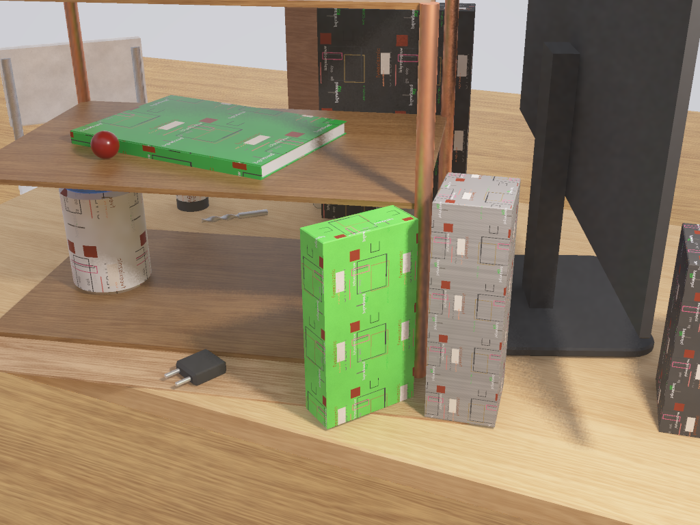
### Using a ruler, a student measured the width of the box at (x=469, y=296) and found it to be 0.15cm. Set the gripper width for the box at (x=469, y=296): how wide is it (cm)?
0.15cm can't be right. It looks like about 6.8cm.

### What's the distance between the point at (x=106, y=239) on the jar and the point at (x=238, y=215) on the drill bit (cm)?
roughly 27.2cm

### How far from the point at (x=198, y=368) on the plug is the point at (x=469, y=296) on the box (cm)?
roughly 27.5cm

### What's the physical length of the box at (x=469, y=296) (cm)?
roughly 21.5cm

